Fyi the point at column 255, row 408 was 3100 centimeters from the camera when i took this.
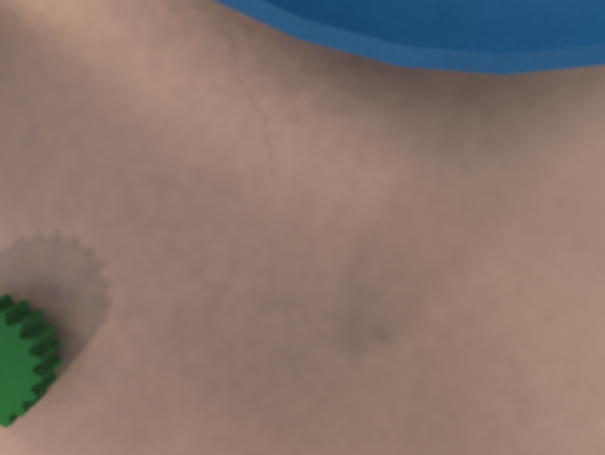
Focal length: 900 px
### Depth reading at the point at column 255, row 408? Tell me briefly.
3100 centimeters can't be right. It looks like about 17.5 centimeters.

